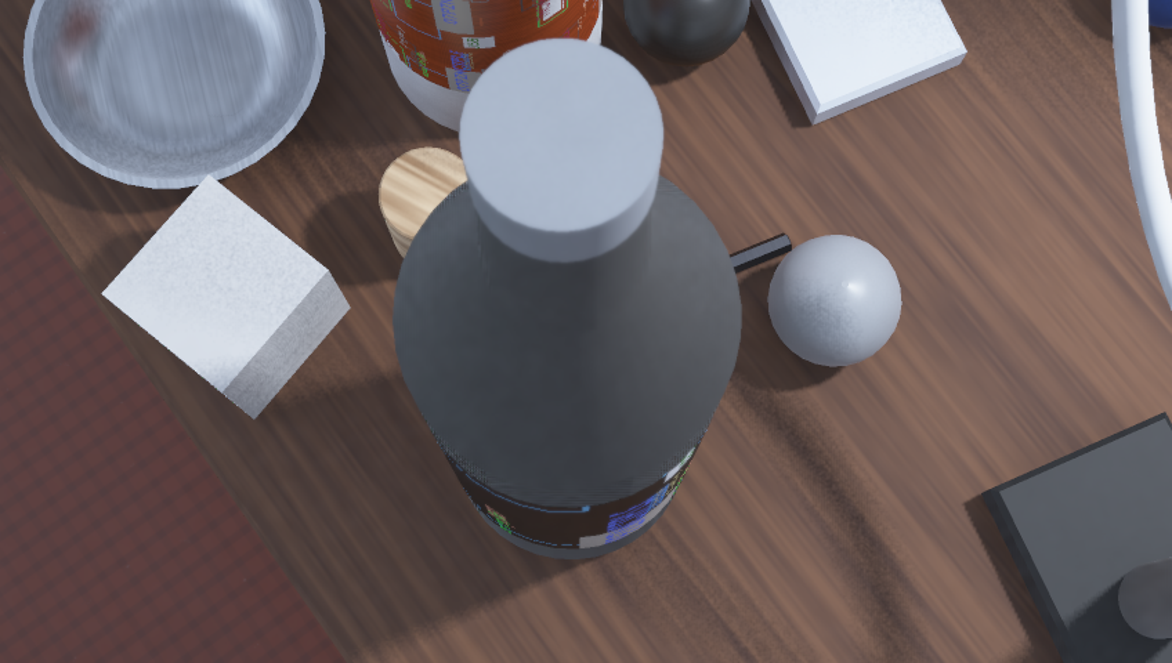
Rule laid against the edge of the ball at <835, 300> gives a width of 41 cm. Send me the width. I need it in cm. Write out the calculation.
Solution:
41 cm can't be right, so I'll go by the picture.
Depth ≈ 50.6 cm
Edges: (769, 300), (900, 300)
Size in the image = 900 - 769 = 131 px
Focal length ≈ 1590 px
Real size = depth × size in the image / focal length = 50.6 × 131 / 1590 = 4.2 cm
